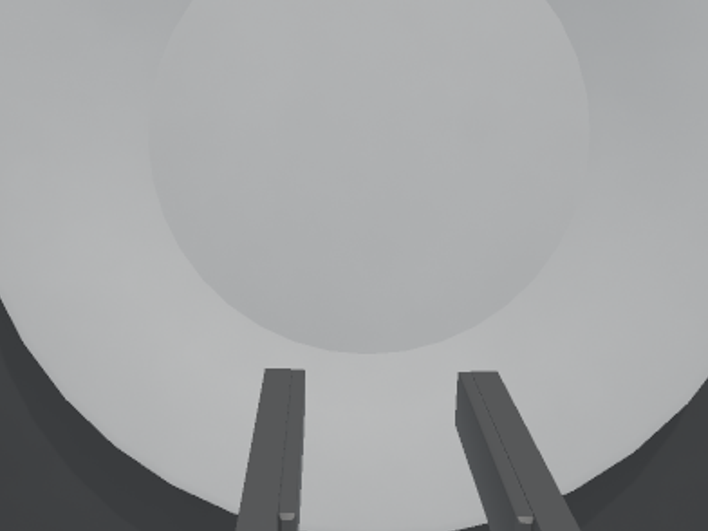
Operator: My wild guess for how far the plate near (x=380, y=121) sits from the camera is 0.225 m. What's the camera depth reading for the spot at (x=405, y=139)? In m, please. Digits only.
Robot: 0.229
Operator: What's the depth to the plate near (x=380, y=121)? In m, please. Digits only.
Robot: 0.228
